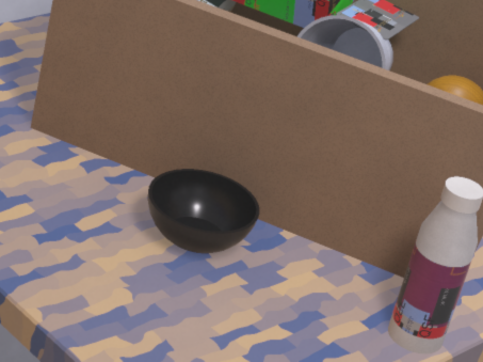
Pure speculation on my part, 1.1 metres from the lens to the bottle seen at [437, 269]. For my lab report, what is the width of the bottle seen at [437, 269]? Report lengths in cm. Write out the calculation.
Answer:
Distance from the camera ≈ 123.6 cm
Edge pixels: (412, 256), (466, 273)
Apparent size = √((466 − 412)² + (273 − 256)²) = 57 px
Focal length ≈ 1610 px
Actual size = distance from the camera × apparent size / focal length = 123.6 × 57 / 1610 = 4.4 cm
